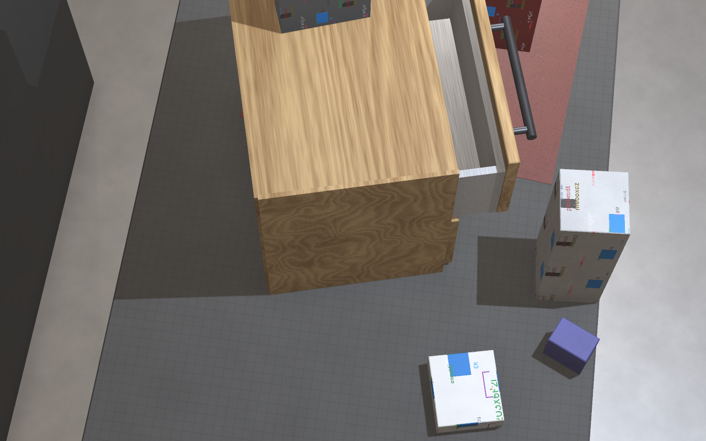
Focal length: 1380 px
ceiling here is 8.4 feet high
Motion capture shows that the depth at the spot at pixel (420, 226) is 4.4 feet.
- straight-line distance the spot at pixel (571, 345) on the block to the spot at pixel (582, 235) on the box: 0.5 feet
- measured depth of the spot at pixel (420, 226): 4.4 feet
